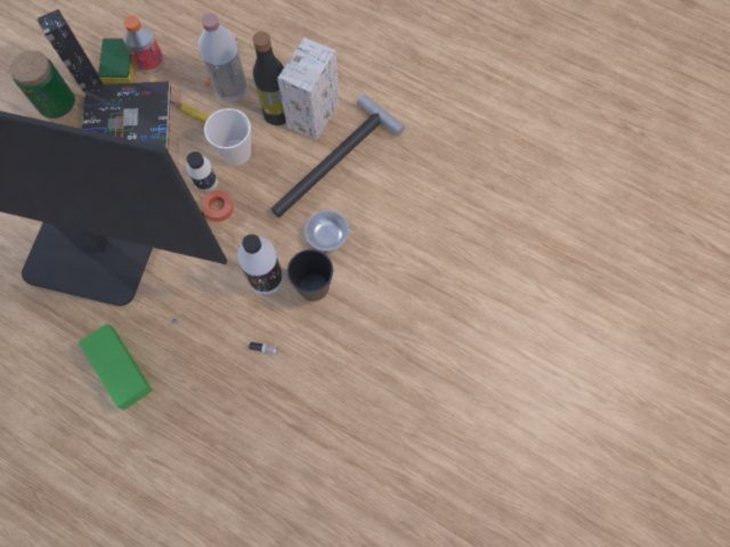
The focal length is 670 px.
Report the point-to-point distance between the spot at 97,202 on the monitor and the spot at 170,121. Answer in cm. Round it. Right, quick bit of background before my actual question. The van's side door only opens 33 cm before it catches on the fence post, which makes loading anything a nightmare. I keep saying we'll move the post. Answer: 45 cm
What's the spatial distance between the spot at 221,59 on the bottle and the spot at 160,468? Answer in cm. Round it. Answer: 75 cm
